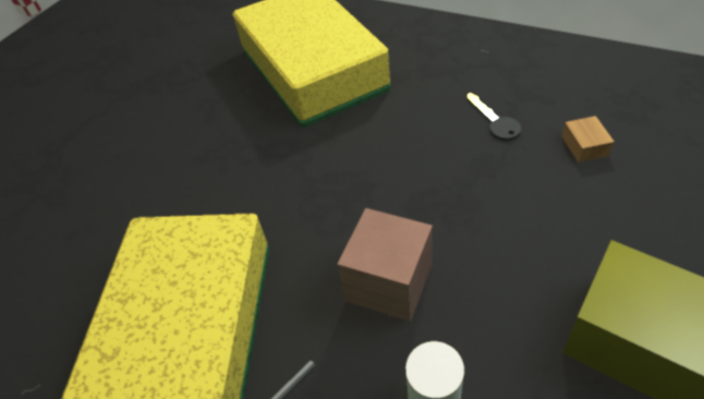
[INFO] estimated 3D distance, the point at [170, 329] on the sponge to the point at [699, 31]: 2.08 m
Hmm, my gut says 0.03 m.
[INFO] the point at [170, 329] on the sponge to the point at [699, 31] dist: 2.08 m
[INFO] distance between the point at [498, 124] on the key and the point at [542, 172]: 0.05 m
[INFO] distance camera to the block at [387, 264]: 0.27 m
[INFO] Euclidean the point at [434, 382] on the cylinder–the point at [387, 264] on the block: 0.06 m
